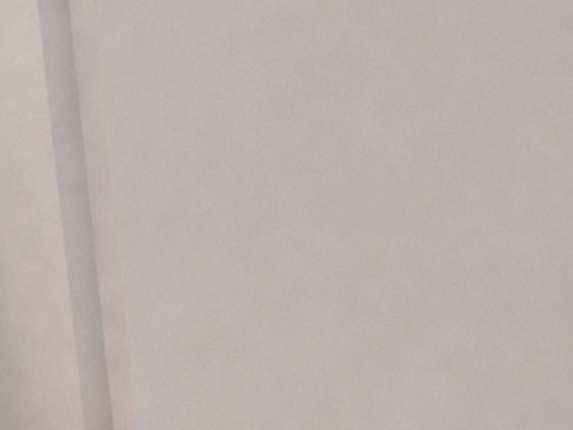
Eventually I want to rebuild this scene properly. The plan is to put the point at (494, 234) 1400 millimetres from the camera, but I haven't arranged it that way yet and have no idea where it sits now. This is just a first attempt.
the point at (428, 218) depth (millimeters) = 441
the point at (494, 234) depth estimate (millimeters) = 446
